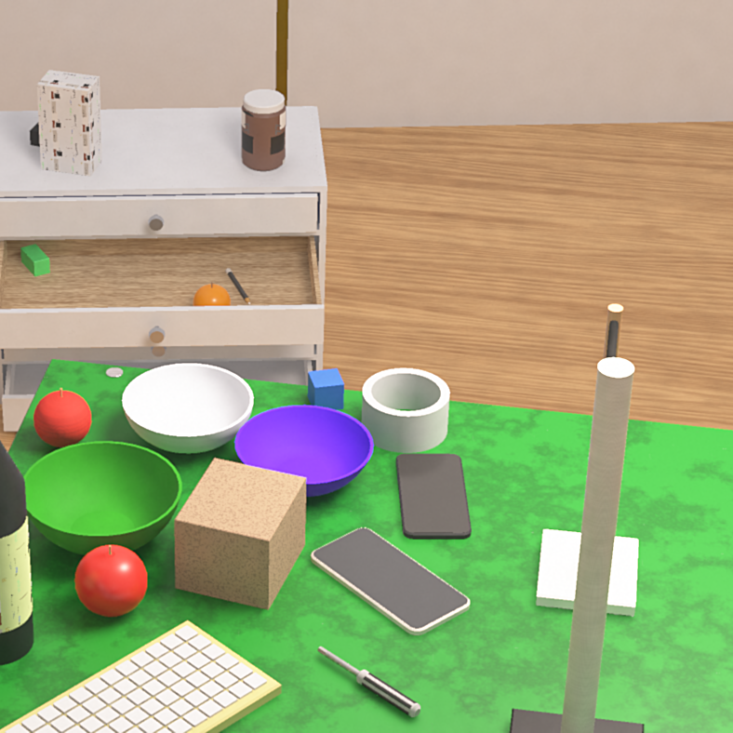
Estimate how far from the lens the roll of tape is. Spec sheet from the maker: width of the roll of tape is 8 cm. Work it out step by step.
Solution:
True span = 8.0 cm, as given
Endpoints: (362, 410), (447, 410)
Span in the image = 447 - 362 = 85 px
Focal length ~ 2340 px
Distance from the camera = focal length * true span / span in the image = 2340 * 8.0 / 85 = 220.2 cm
